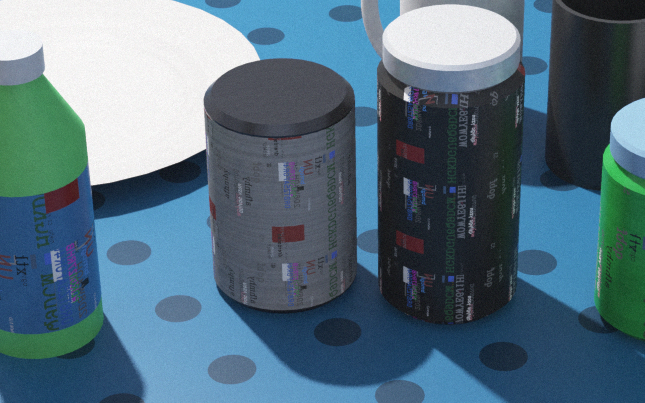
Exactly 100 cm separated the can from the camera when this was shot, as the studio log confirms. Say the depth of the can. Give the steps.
Depth ~ 100.0 cm (given)
Answer: 100.0 cm
